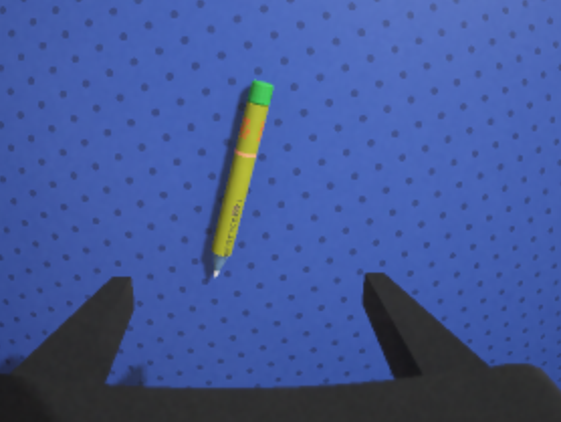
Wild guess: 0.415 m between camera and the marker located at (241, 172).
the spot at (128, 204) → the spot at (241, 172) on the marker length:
0.066 m
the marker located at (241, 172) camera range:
0.244 m
